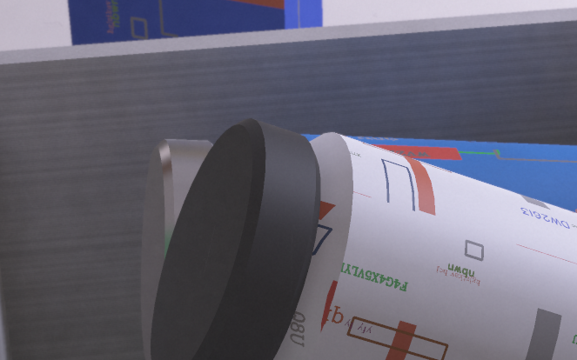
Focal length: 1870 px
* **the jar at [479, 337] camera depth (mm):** 373
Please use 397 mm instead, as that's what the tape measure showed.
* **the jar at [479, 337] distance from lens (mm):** 397
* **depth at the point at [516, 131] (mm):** 577
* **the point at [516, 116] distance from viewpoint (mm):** 574
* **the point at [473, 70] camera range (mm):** 563
